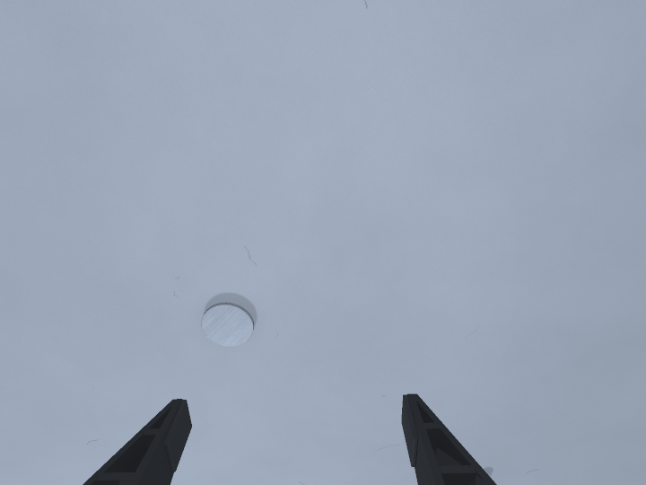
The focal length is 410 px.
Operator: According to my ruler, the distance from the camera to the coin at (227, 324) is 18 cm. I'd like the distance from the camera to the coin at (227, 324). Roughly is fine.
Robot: 18 cm
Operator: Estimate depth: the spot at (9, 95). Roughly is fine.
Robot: 14 cm
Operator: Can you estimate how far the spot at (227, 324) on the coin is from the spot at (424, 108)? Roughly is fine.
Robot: 12 cm
